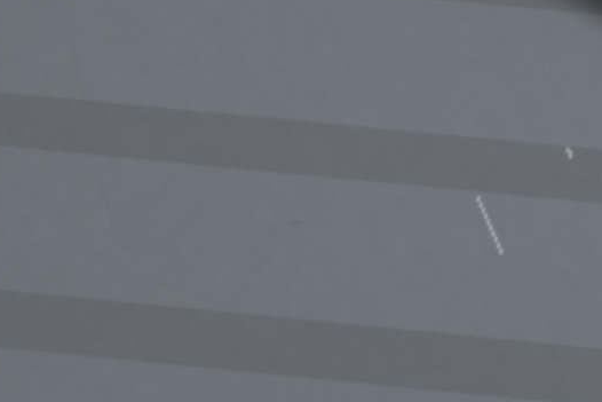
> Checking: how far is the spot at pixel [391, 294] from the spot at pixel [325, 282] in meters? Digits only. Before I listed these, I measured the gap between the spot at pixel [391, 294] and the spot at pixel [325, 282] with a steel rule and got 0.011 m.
0.011
